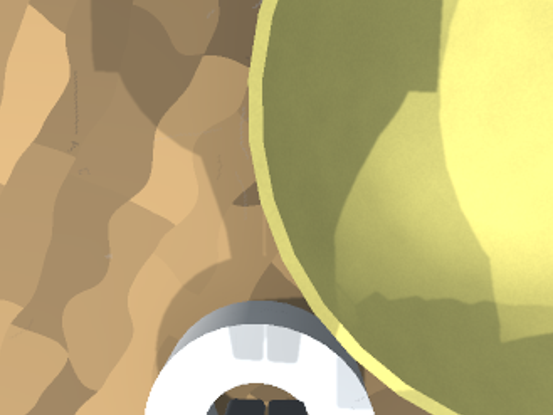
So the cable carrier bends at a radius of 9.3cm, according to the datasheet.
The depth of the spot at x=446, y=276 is 12.3cm.
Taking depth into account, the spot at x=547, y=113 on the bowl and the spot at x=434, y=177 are 3.5cm apart.
